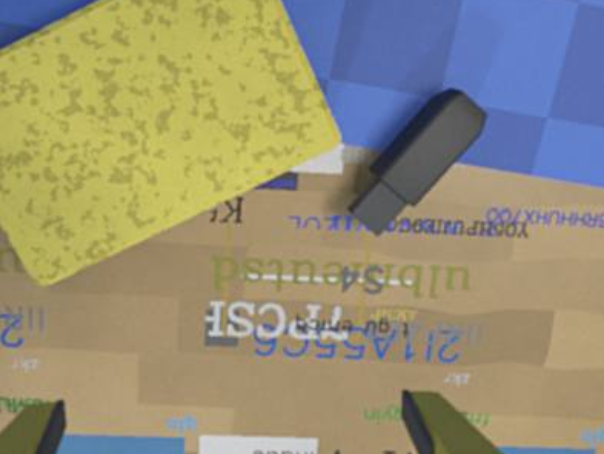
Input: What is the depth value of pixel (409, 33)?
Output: roughly 23.3 cm
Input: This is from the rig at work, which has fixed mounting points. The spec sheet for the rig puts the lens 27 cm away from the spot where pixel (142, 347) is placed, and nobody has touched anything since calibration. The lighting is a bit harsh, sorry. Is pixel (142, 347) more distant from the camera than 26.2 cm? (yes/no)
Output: yes
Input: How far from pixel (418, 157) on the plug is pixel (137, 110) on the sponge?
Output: roughly 9.4 cm
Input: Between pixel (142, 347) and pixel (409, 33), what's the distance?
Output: roughly 15.1 cm
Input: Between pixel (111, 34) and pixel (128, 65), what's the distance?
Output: roughly 1 cm
